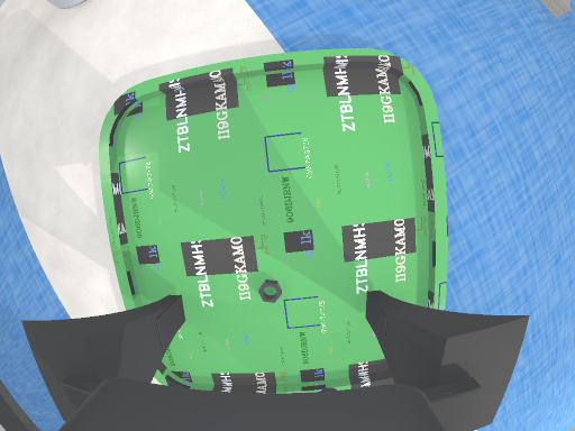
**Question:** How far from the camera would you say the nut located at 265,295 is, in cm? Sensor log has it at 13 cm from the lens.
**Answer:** Based on your figure, 13 centimeters.

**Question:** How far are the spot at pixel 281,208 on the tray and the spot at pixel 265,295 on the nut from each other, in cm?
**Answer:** 4.2 centimeters

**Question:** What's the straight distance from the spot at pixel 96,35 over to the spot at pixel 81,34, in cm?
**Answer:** 1.5 centimeters

